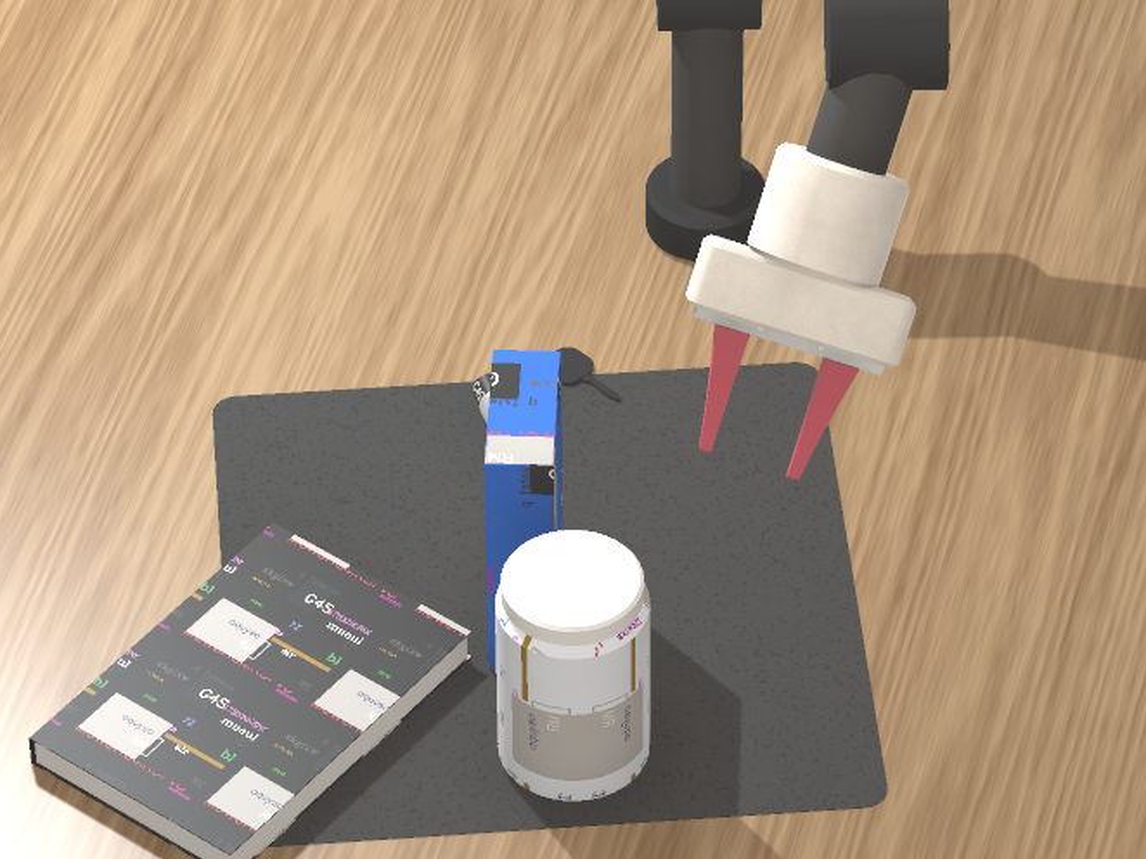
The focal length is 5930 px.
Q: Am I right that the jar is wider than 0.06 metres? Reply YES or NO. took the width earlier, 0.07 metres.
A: YES
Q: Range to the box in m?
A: around 2.74 metres
